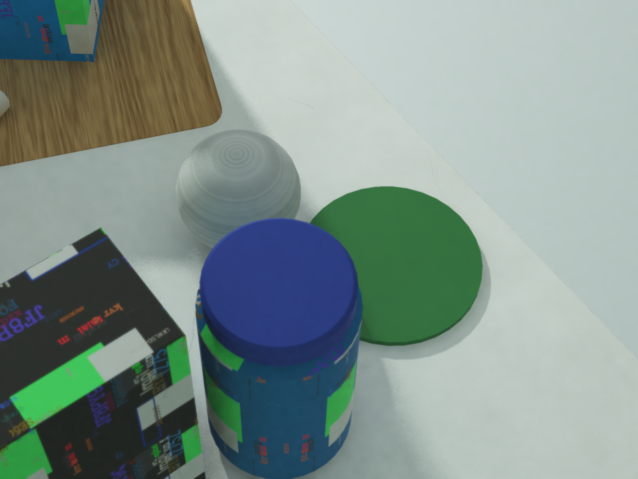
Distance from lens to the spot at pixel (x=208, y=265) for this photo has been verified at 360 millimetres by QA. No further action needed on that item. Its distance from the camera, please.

The camera is 360 millimetres from the spot at pixel (x=208, y=265).

